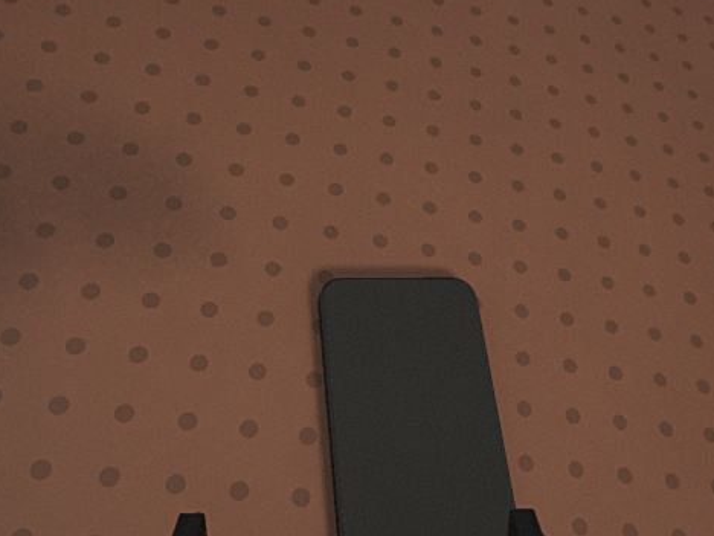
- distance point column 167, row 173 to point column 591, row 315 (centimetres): 20.5
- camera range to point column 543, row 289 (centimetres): 32.7
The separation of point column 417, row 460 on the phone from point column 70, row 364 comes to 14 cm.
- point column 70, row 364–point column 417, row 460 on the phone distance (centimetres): 14
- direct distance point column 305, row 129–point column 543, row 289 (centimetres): 14.1
